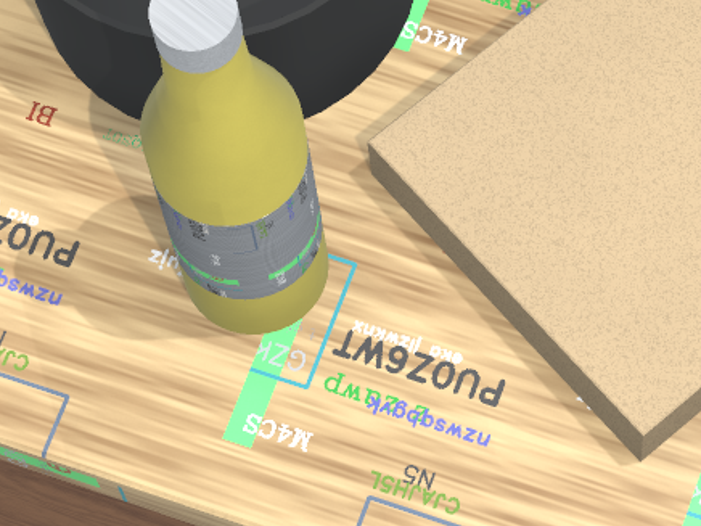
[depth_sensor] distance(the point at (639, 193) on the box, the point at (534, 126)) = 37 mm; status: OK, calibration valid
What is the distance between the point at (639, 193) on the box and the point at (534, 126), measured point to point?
37 mm
